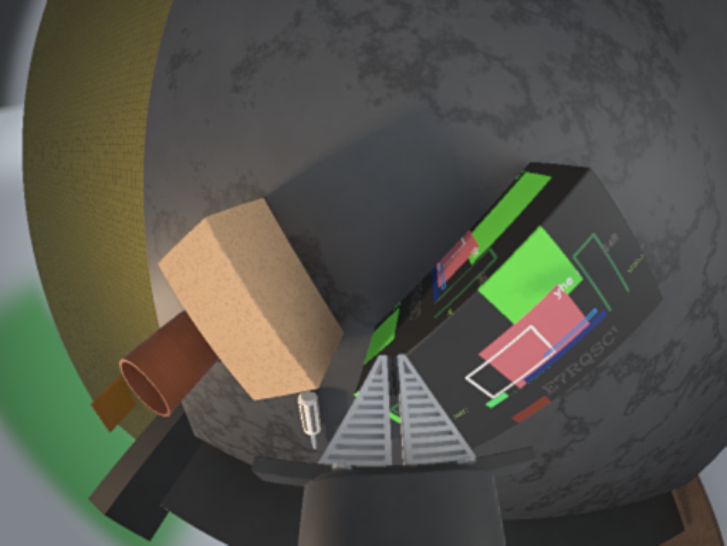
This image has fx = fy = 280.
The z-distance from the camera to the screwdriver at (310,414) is 11 inches.
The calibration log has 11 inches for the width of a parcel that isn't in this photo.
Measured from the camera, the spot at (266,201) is 9 inches away.
